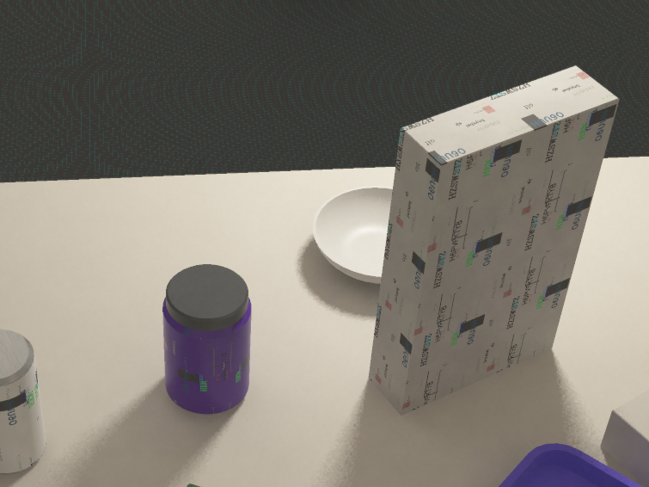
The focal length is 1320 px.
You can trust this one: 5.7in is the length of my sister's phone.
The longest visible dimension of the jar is 5.4in.
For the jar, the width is 3in.
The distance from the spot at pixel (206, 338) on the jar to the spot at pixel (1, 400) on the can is 7.2in.
